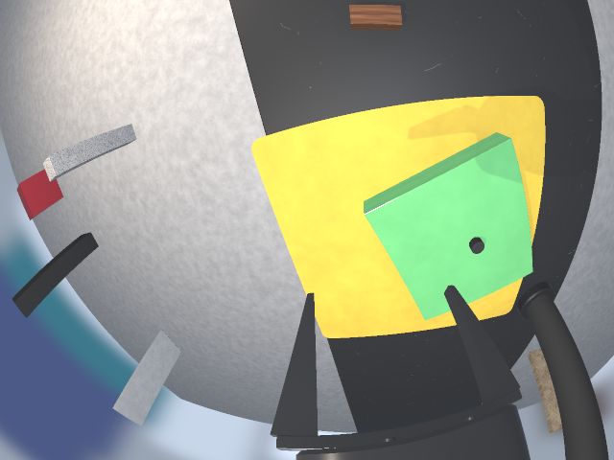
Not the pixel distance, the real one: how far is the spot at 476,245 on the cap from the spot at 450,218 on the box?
0.054 m
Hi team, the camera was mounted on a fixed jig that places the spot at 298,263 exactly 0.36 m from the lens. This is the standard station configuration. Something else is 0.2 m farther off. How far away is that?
0.56 m
